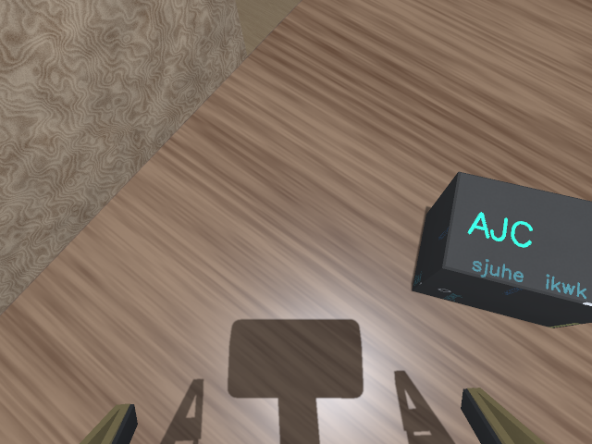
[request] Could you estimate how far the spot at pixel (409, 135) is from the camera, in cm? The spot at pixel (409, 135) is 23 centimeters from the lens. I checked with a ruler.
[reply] 23cm
